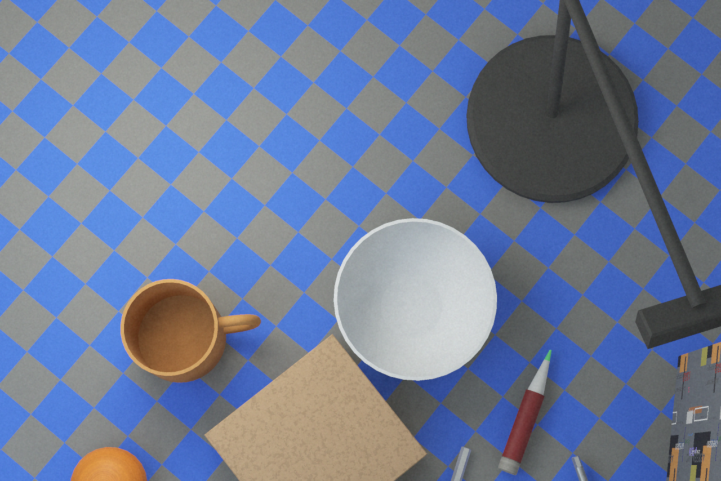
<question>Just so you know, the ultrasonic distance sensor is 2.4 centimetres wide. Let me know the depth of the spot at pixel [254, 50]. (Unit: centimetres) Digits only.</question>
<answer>129.9</answer>
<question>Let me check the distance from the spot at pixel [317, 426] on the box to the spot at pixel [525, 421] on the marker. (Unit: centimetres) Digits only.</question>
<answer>20.1</answer>
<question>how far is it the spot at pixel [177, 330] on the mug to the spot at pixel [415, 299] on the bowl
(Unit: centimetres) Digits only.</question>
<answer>23</answer>
